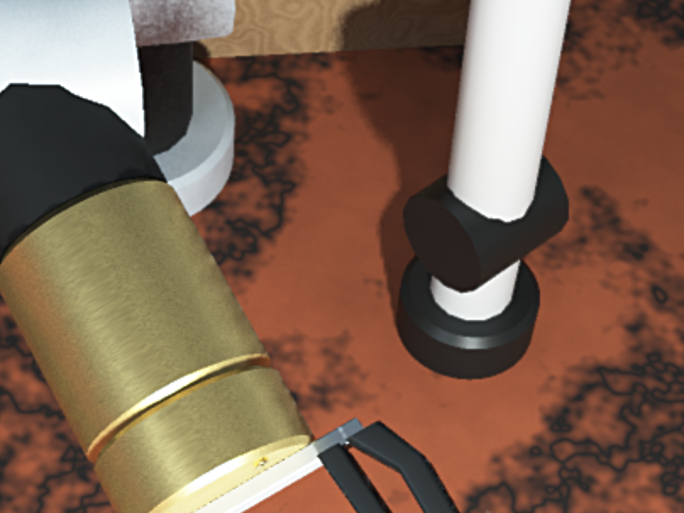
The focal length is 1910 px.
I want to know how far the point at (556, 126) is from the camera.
43 in.
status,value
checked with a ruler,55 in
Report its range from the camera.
55 in.
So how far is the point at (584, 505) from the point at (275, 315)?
9 in.
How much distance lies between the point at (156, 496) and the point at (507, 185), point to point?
18 in.
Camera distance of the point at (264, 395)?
29 in.
